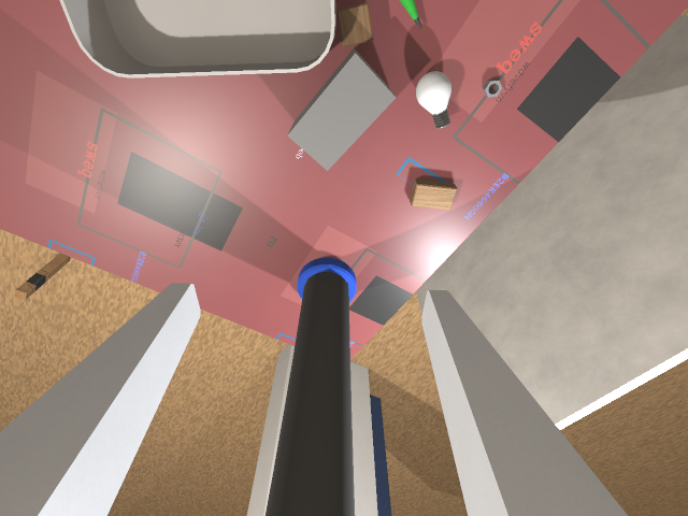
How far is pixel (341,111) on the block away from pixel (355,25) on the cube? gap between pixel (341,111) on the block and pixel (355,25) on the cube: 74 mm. 74 mm.
